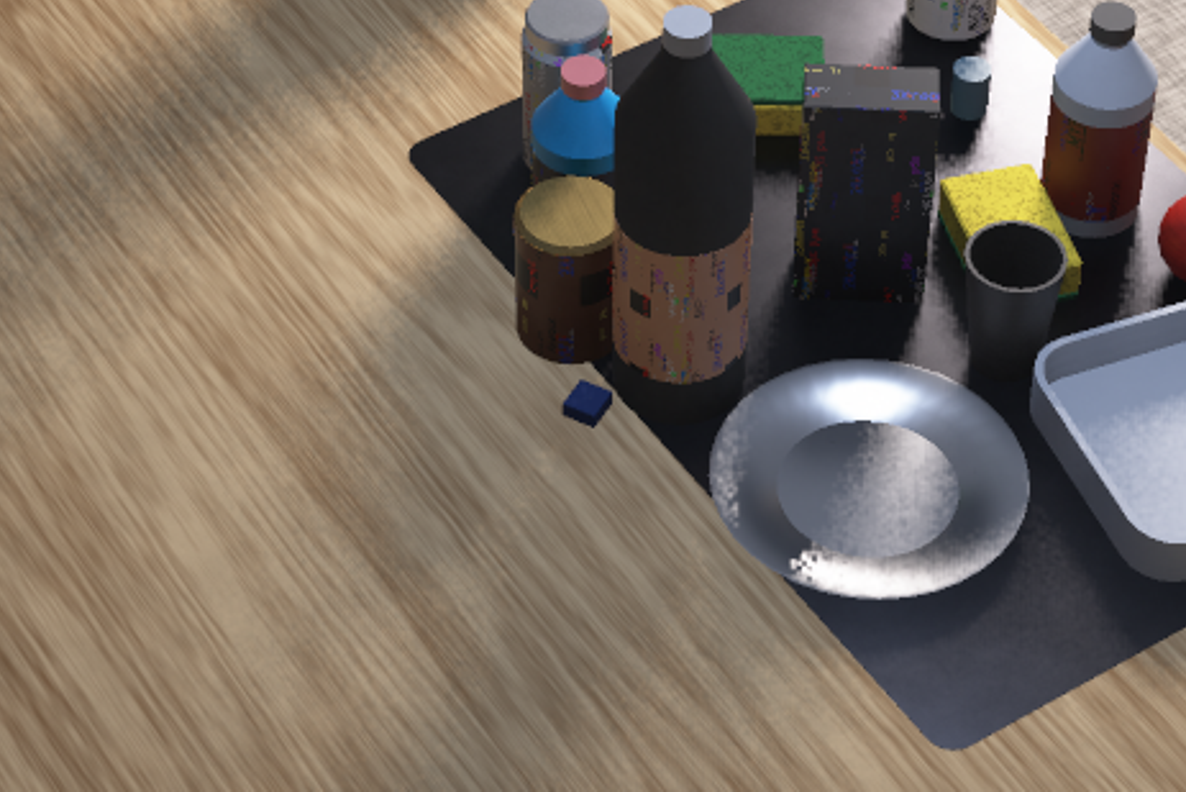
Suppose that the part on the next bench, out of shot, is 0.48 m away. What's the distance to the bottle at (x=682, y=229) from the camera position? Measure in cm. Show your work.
True span ≈ 8.6 cm
Edge pixels: (613, 213), (751, 217)
Apparent span = sqrt((751 - 613)^2 + (217 - 213)^2) = 138 px
Focal length ≈ 3570 px
Depth = focal length * true span / apparent span = 3570 * 8.6 / 138 = 222.5 cm
